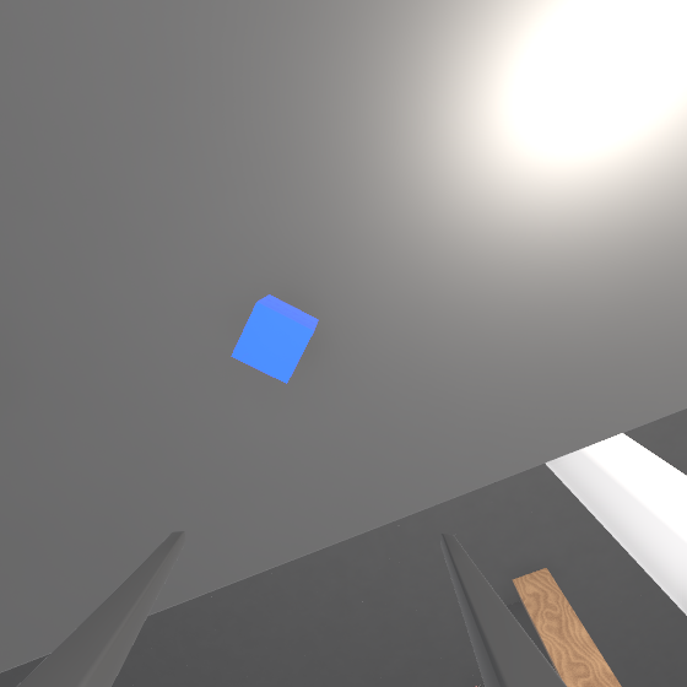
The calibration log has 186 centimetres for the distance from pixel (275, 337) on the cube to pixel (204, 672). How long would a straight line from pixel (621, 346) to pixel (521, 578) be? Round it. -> Straight line: 147 centimetres.
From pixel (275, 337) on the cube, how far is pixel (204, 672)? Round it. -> 186 centimetres
